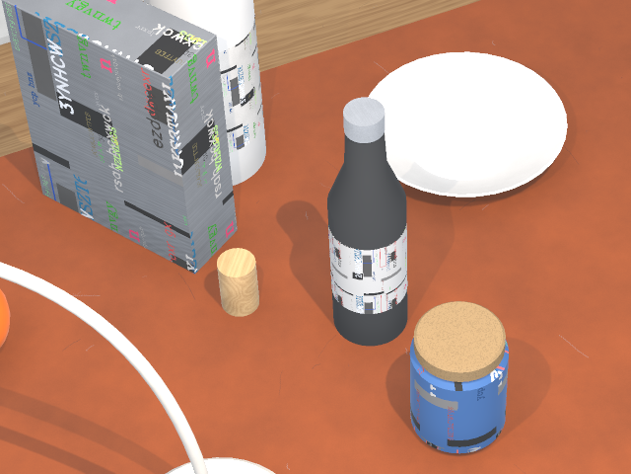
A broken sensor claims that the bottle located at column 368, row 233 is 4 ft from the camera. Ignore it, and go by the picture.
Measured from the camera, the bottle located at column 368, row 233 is 5 ft away.
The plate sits 6 ft from the camera.
